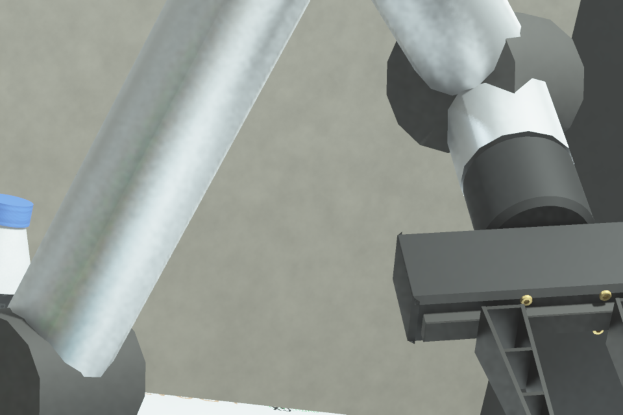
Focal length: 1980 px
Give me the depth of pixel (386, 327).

387.9 cm.

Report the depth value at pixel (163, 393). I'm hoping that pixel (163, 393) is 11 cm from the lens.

374.4 cm.

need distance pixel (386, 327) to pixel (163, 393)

46.1 cm.

